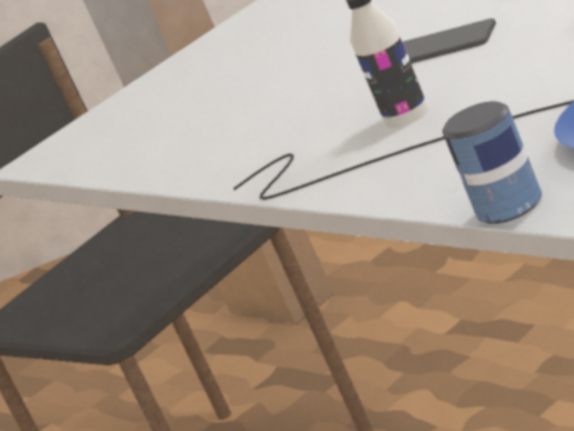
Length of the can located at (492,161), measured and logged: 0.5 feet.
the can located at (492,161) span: 0.5 feet
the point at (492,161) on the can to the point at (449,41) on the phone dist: 2.3 feet
